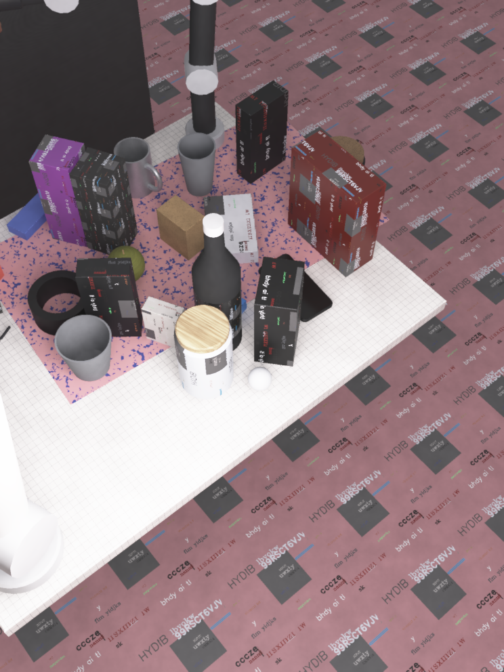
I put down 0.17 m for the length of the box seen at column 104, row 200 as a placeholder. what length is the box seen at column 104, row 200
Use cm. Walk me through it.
Distance ≈ 149.9 cm
Opposite edges: (93, 148), (112, 250)
Size in pixels = √((112 − 93)² + (250 − 148)²) = 104 px
Focal length ≈ 860 px
Physical size = distance × size in pixels ÷ focal length = 149.9 × 104 ÷ 860 = 18.1 cm
